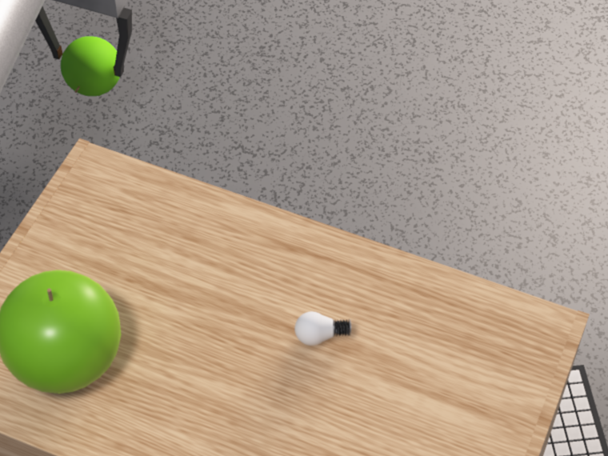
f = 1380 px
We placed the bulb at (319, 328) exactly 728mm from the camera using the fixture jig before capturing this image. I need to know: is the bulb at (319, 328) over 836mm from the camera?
Nope.
